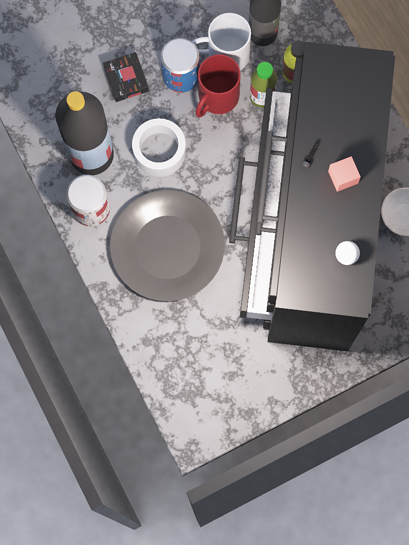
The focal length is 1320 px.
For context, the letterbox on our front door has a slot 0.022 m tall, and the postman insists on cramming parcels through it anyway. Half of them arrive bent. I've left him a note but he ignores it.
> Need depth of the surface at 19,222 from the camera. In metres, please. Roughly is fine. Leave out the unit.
3.3
